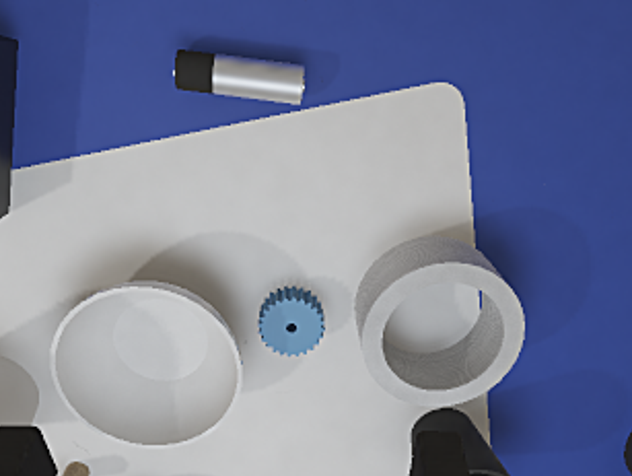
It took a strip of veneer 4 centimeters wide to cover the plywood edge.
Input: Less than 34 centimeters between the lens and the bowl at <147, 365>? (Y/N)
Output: N.
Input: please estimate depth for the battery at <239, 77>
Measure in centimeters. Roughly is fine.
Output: Around 34 centimeters.
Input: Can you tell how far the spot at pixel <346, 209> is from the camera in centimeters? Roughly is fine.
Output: Around 39 centimeters.
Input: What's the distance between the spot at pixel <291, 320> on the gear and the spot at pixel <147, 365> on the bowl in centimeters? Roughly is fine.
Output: Around 11 centimeters.
